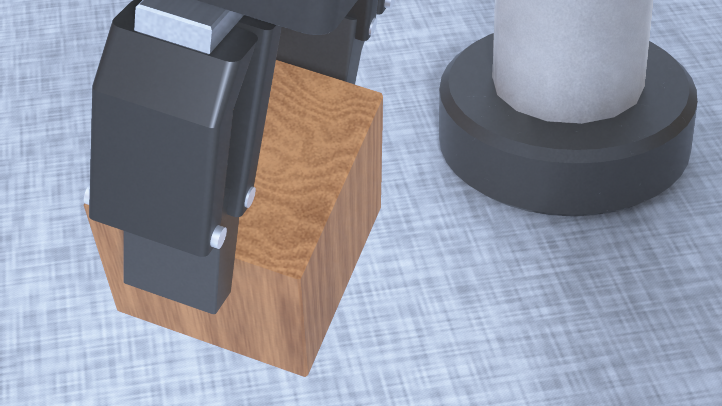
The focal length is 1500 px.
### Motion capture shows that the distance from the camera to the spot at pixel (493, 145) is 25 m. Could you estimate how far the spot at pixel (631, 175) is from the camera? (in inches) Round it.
25 inches

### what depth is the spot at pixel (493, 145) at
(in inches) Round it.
It looks closer to 25 inches, so I'd double-check that 25 m.

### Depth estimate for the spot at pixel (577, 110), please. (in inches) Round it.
25 inches

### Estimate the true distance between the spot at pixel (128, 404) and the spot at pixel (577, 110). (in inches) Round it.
9 inches

